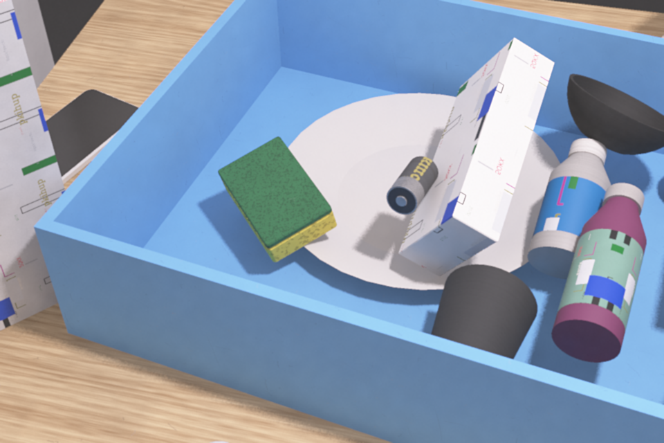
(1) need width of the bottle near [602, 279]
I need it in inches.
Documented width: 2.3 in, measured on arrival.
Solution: I'll go with the given 2.3 in.
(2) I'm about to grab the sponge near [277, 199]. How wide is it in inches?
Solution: 3.1 in wide.
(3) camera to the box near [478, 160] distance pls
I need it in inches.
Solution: 36.6 in.
